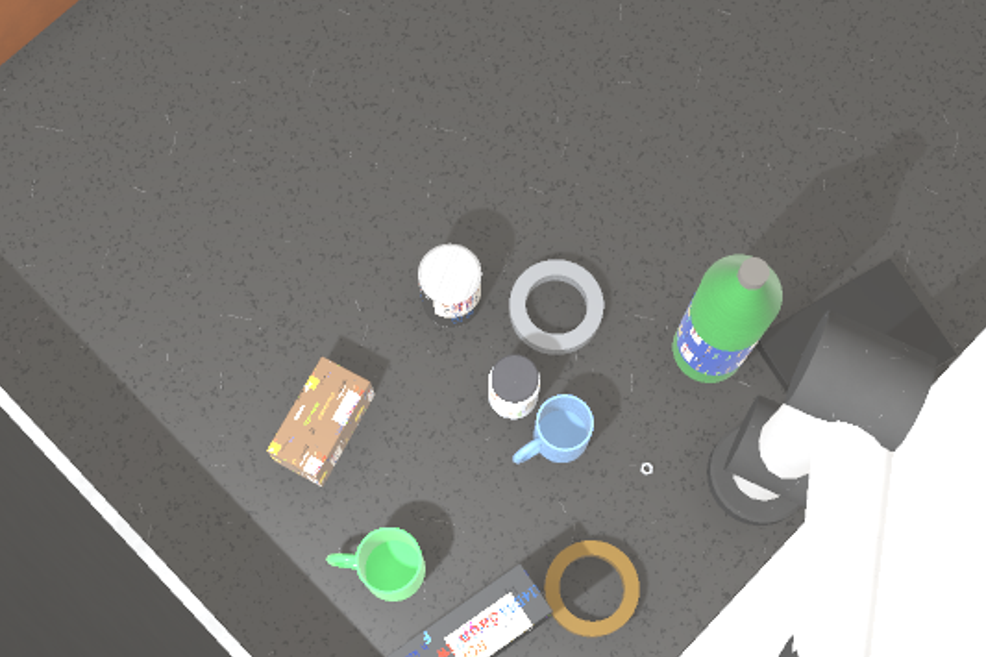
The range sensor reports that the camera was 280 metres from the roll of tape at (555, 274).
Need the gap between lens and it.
Roughly 1.74 metres. The 280 metres figure must have the wrong number or unit.
